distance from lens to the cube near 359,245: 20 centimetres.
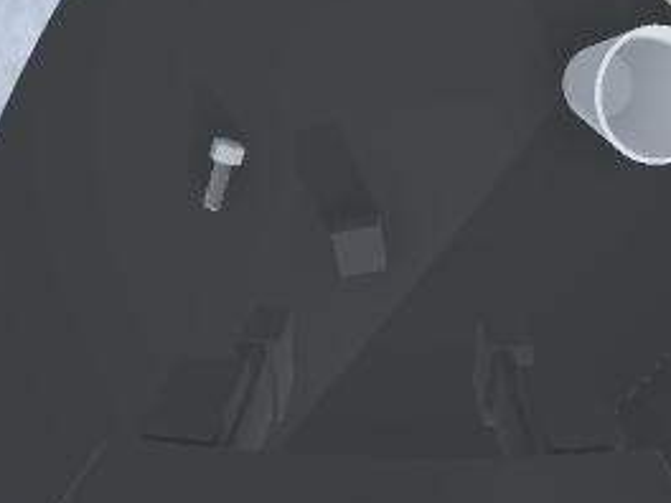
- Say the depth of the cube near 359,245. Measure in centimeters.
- The depth is 20 centimetres.
